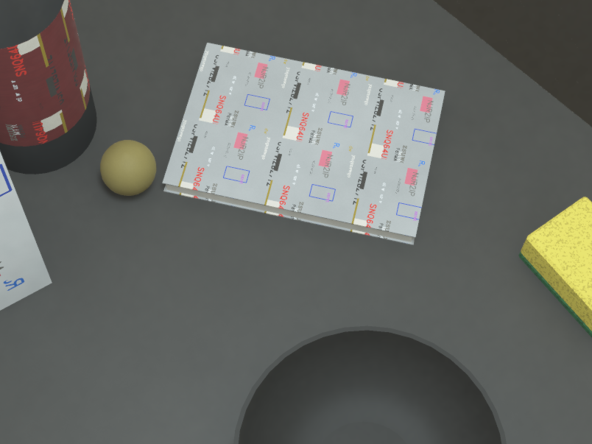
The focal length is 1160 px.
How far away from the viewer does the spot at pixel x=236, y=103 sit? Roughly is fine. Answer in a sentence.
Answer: Seen from the camera, the spot at pixel x=236, y=103 lies at a depth of 86 centimeters.
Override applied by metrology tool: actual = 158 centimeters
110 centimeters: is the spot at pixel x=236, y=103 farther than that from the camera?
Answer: Yep.
